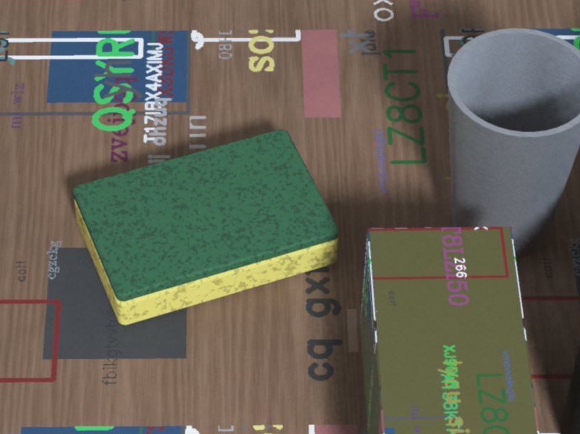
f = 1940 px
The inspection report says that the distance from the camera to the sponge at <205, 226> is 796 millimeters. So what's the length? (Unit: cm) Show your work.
Depth = 79.6 cm, as given
Edge pixels: (92, 258), (319, 190)
Apparent size = √((319 - 92)² + (258 - 190)²) = 237 px
Actual size = depth · apparent size / focal length = 79.6 · 237 / 1940 = 9.7 cm
